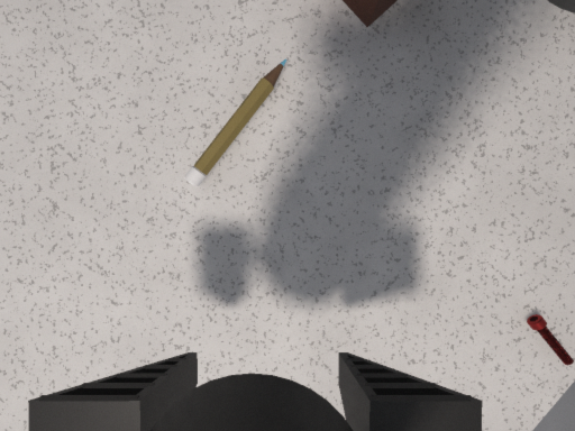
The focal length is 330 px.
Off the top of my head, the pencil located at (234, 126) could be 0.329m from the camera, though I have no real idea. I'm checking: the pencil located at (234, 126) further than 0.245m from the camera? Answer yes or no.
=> No.
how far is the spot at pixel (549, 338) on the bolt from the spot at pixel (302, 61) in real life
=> It's about 0.234m.
